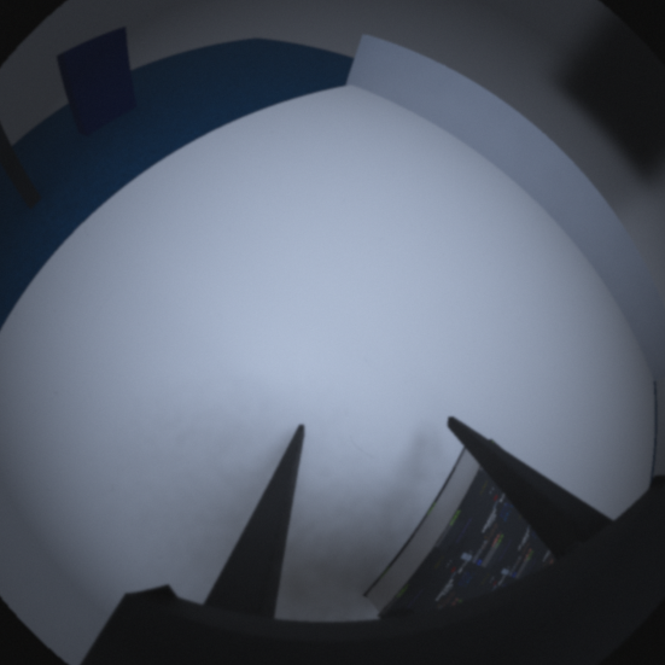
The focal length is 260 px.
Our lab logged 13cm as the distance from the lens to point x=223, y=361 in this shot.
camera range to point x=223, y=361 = 13cm
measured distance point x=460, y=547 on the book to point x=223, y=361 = 16.4cm
